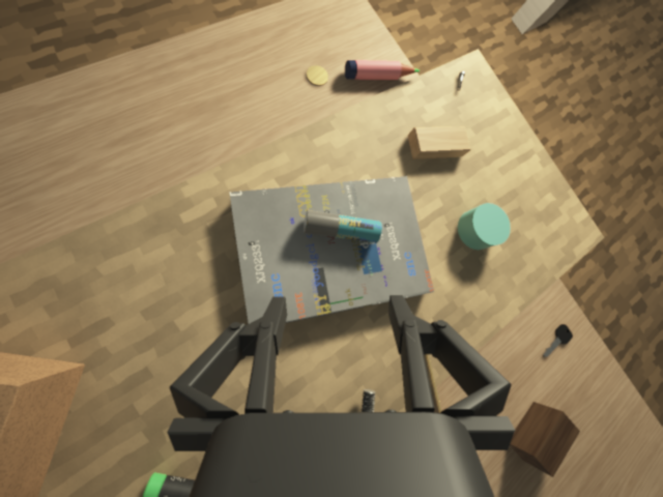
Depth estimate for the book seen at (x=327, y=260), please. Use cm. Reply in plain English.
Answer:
About 28.5cm.
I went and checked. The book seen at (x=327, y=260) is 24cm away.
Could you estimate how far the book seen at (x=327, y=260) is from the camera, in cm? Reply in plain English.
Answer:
No need to estimate: it's 24cm.
